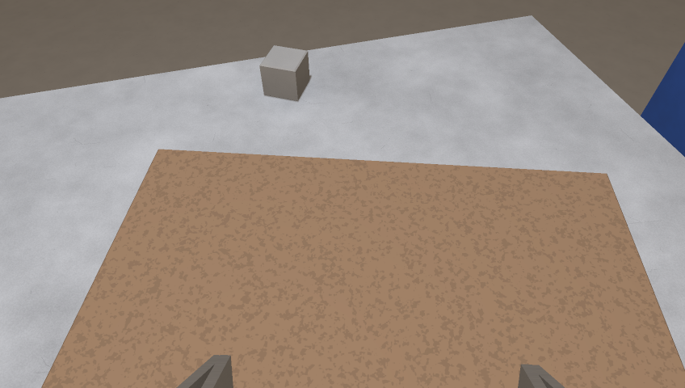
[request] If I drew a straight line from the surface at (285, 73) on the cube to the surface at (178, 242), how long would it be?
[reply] Going straight from the surface at (285, 73) on the cube to the surface at (178, 242) covers 8.4 in.
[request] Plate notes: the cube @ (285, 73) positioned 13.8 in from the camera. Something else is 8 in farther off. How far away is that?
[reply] It works out to 21.8 in.
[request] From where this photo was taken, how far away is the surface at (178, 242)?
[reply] Along the camera's viewing axis, the surface at (178, 242) is 6.6 in out.
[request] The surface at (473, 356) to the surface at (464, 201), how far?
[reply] The 3D distance between the surface at (473, 356) and the surface at (464, 201) comes to 2.4 in.
